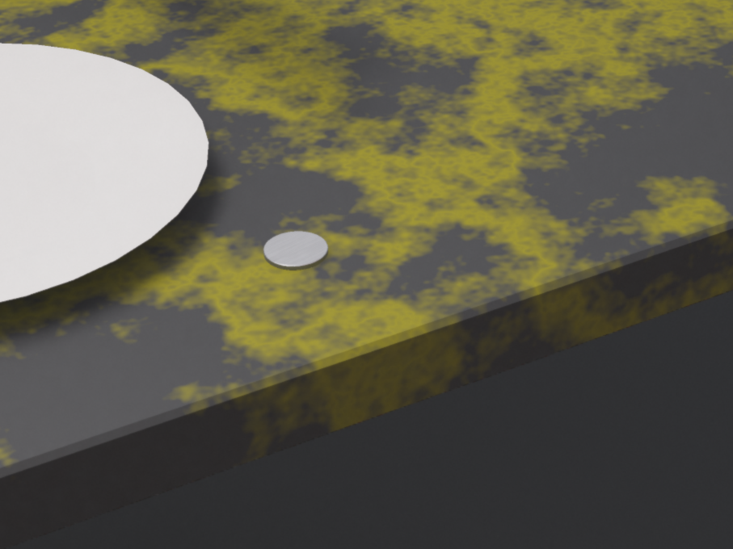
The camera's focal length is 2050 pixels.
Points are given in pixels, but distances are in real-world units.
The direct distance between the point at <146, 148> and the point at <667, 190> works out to 7 inches.
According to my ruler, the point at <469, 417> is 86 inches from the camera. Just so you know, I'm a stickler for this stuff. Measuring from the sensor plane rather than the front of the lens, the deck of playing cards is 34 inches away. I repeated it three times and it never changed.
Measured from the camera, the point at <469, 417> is 86 inches away.
